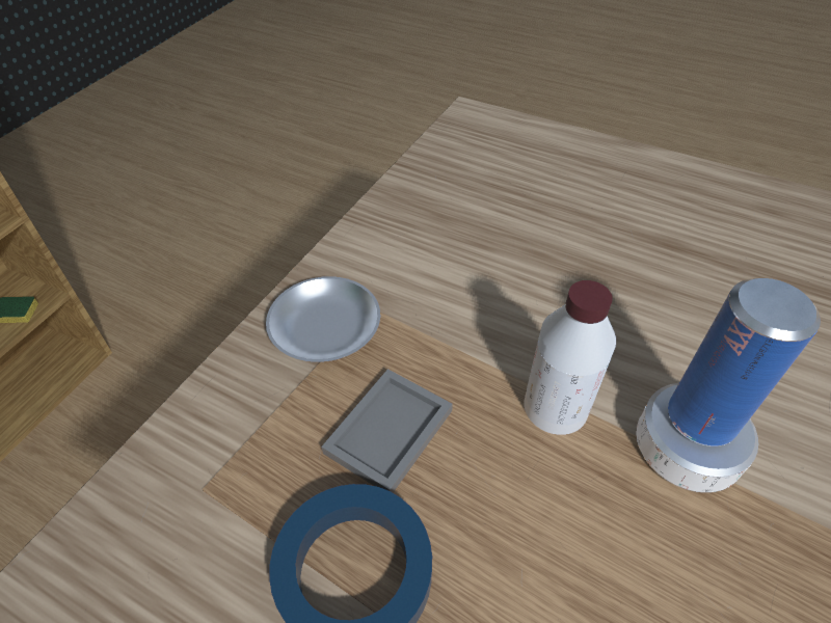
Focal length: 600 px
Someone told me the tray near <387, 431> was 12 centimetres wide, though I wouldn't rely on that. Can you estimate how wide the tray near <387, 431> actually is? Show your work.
Distance ≈ 49.2 cm
Edge pixels: (356, 406), (421, 452)
Size in the image = sqrt((421 - 356)^2 + (452 - 406)^2) = 80 px
Real size = distance * size in the image / focal length = 49.2 * 80 / 600 = 6.6 cm
